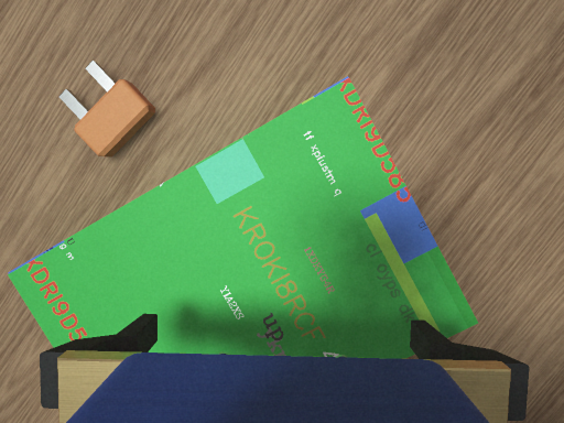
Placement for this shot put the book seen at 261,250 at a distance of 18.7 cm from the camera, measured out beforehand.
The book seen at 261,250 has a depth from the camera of 18.7 cm.
